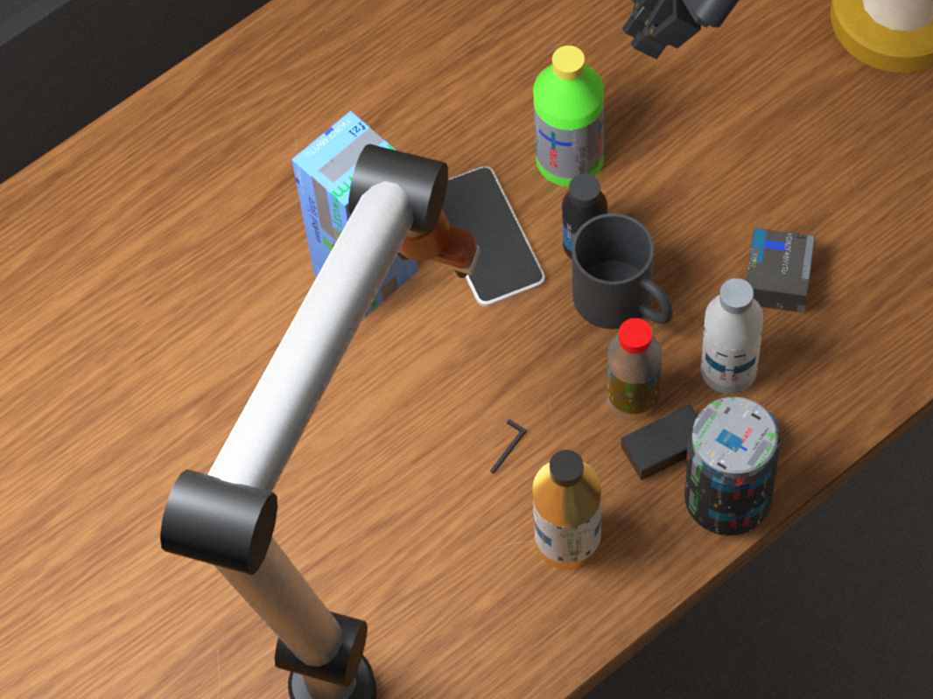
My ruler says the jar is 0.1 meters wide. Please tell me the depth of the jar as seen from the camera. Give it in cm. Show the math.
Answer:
Actual size = 10.0 cm (your figure)
Edges: (686, 462), (776, 470)
Apparent size = sqrt((776 - 686)**2 + (470 - 462)**2) = 90 px
Focal length ~ 2590 px
Depth = focal length * actual size / apparent size = 2590 * 10.0 / 90 = 287.8 cm
